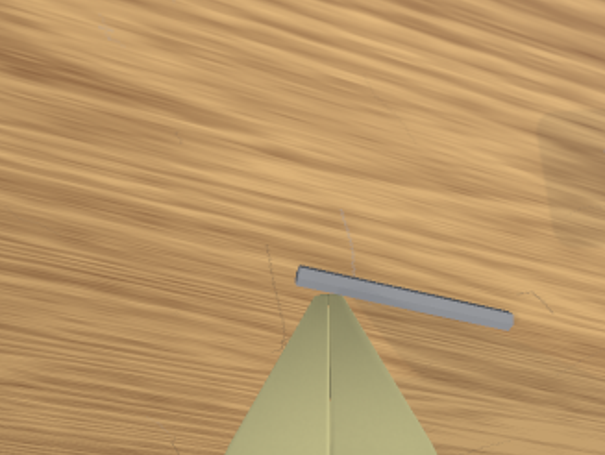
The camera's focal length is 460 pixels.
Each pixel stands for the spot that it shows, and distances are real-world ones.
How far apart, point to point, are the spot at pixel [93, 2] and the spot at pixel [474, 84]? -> Approximately 2.9 inches
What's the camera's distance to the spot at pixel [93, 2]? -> Approximately 3.2 inches
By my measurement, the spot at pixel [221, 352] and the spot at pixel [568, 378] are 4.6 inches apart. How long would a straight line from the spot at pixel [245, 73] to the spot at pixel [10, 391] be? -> Approximately 5.9 inches
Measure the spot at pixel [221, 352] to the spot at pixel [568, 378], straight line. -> 4.6 inches
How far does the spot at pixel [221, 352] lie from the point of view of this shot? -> Approximately 6.1 inches
